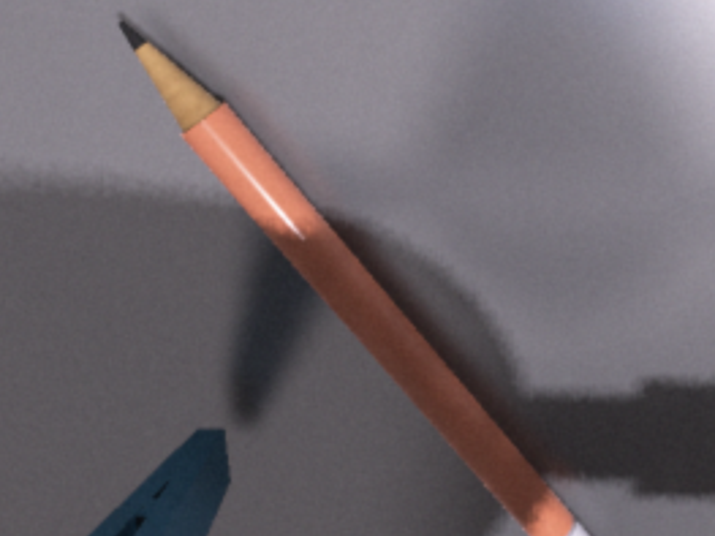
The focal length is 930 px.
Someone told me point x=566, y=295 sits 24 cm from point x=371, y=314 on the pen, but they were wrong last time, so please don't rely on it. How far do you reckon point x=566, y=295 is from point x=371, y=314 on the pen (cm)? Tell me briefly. It's about 2.9 centimeters.
